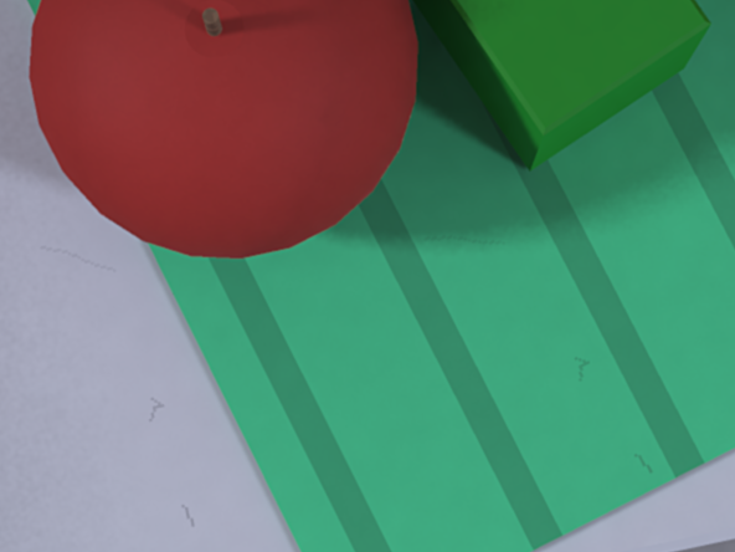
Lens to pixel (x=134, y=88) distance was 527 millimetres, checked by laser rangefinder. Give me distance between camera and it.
527 millimetres.
